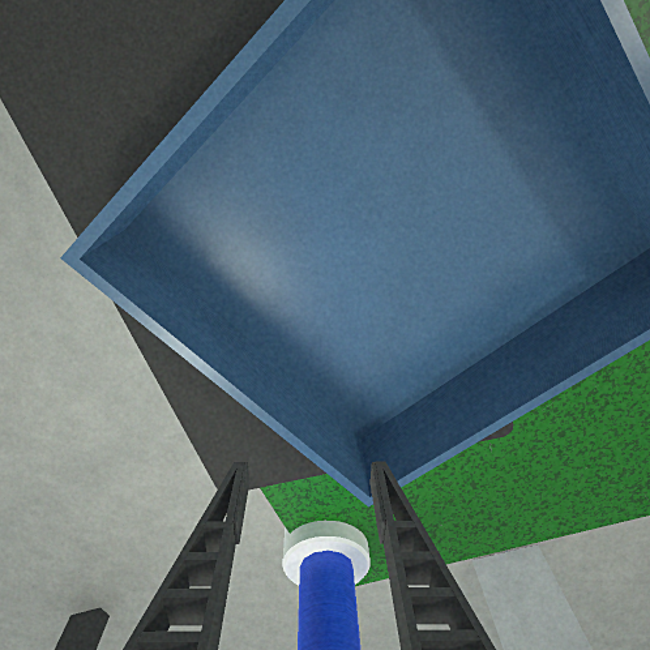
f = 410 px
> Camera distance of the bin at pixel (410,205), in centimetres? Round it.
About 27 centimetres
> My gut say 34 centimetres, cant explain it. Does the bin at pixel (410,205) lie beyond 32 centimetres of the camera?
No
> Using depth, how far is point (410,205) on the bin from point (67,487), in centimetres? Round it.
About 142 centimetres
